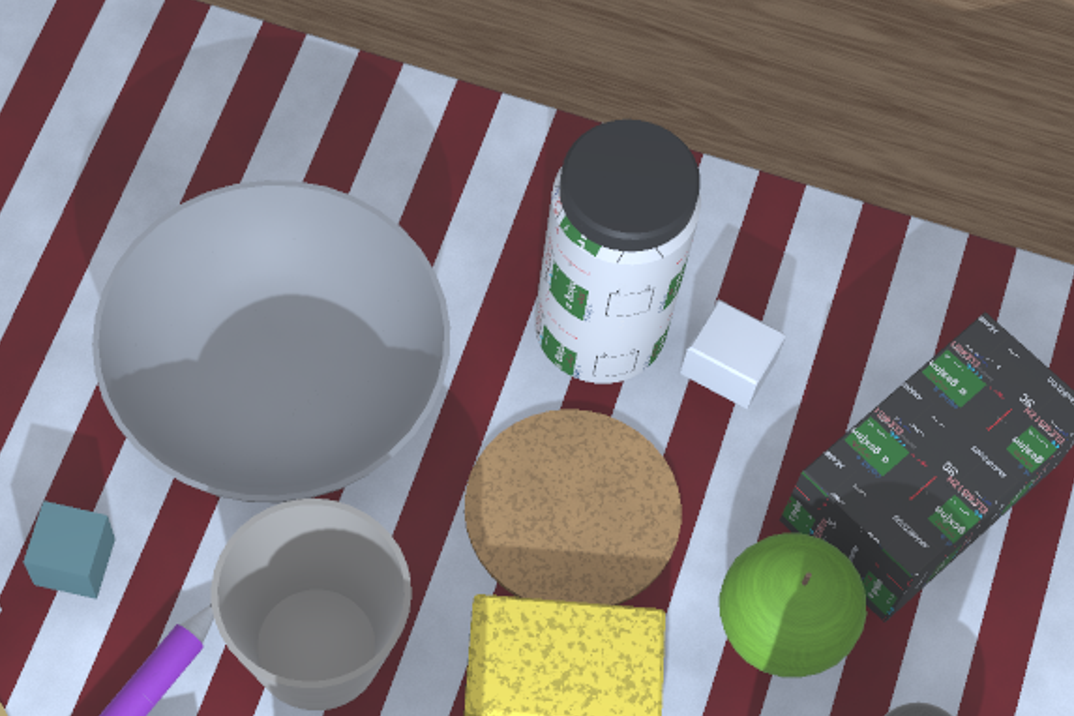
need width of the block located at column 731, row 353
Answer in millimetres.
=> 40 mm
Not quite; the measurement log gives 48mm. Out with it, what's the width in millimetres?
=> 48 mm
